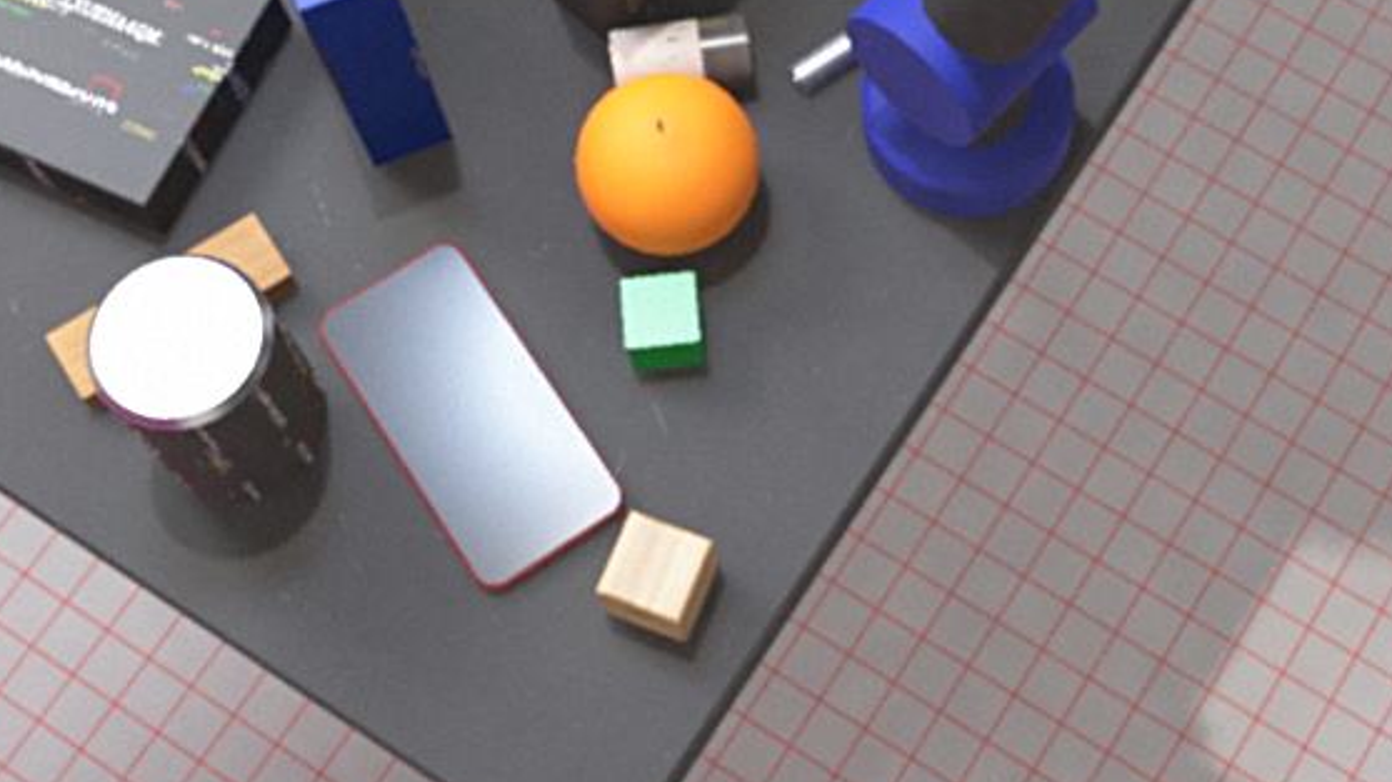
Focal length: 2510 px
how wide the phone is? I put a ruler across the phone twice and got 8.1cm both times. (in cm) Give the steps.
Real span = 8.1 cm (given)
So the width is 8.1 cm.
